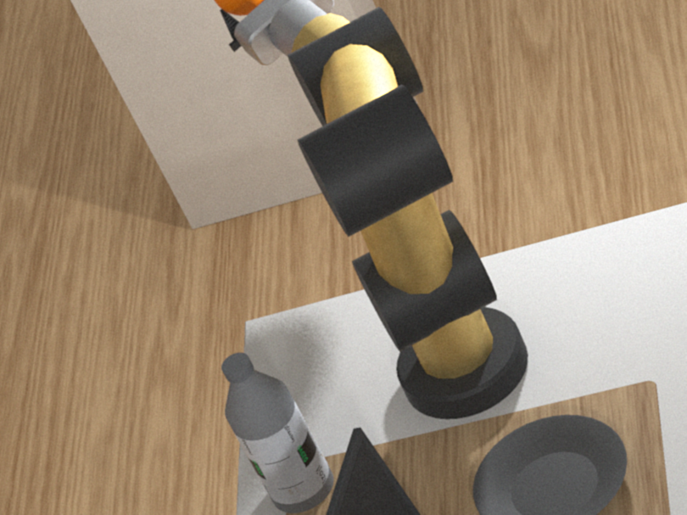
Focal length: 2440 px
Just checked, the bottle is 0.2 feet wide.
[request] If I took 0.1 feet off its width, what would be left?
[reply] That comes to 0.1 feet.
